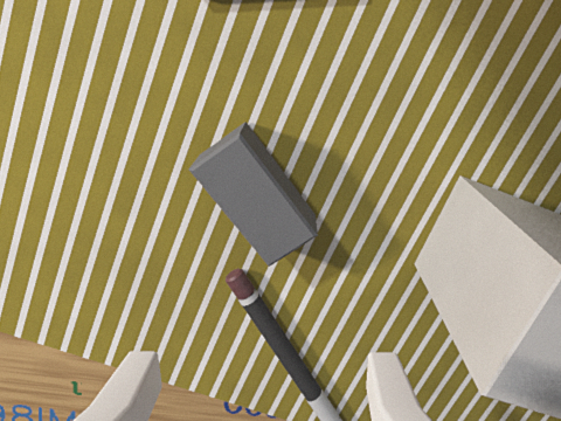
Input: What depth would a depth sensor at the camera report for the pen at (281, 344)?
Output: 0.223 metres
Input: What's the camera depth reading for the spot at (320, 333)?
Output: 0.231 metres
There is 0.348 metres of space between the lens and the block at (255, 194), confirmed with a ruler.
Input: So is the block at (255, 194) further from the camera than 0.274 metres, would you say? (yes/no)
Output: yes
